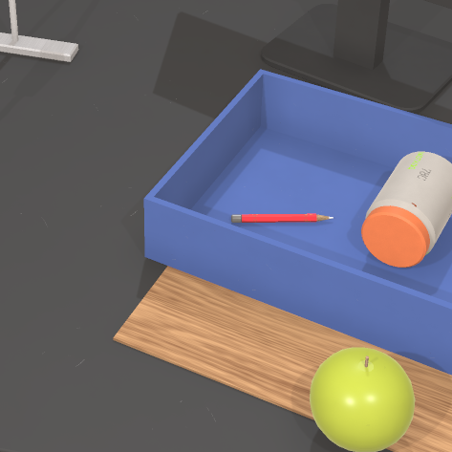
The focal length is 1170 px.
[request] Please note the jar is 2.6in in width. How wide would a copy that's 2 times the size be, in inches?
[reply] 5.2in
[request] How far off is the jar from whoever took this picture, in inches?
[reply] approx. 42.9in
